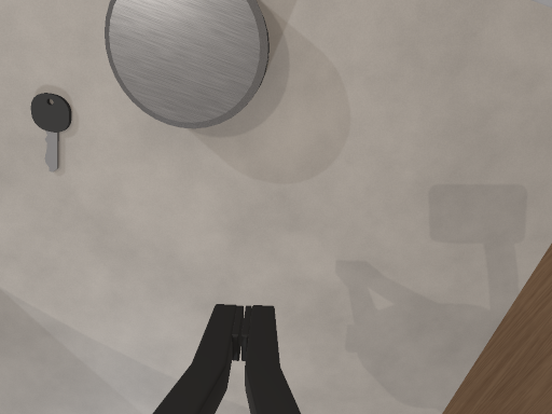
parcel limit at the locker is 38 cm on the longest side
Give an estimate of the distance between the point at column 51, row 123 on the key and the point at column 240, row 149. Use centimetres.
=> 12 cm.
